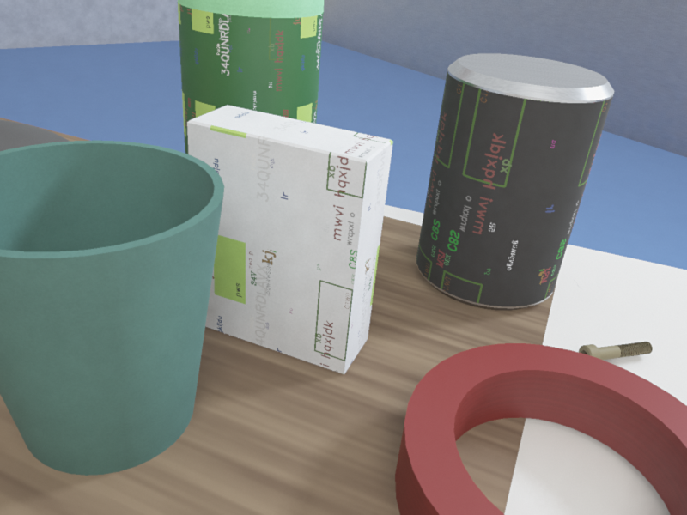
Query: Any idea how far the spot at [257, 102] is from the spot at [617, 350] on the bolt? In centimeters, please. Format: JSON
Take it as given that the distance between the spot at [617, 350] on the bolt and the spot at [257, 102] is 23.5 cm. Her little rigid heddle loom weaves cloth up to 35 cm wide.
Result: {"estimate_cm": 23.5}
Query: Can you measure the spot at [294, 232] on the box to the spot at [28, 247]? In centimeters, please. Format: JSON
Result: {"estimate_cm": 11.1}
